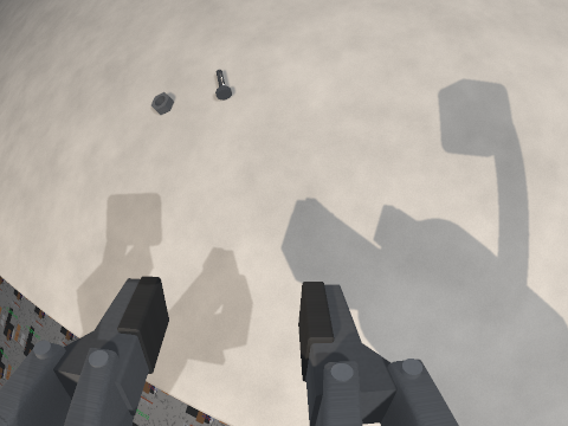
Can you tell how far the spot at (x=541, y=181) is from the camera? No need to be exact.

The depth is 7 inches.

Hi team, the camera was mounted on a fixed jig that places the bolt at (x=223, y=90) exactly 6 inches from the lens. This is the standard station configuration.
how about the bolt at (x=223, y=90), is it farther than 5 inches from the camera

yes

